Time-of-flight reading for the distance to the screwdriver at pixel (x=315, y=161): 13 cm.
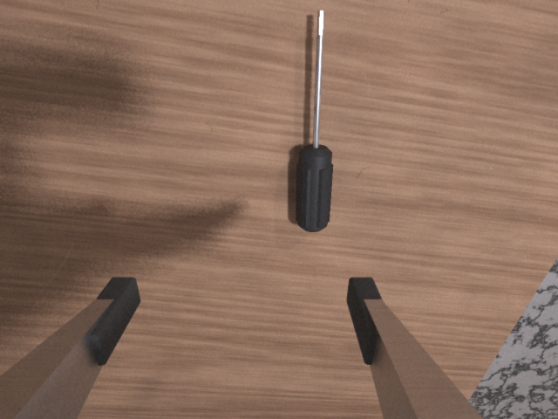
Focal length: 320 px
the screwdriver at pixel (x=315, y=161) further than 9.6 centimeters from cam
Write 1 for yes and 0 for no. 1
